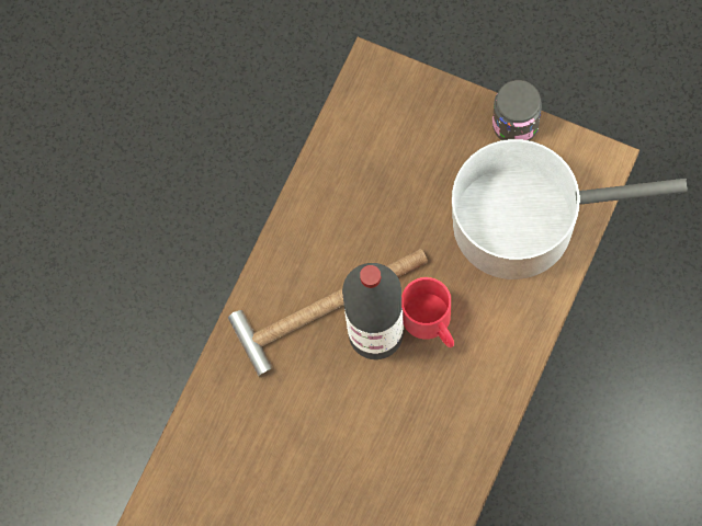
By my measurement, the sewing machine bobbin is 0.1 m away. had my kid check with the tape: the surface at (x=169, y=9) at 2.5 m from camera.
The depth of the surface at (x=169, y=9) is 2.5 m.
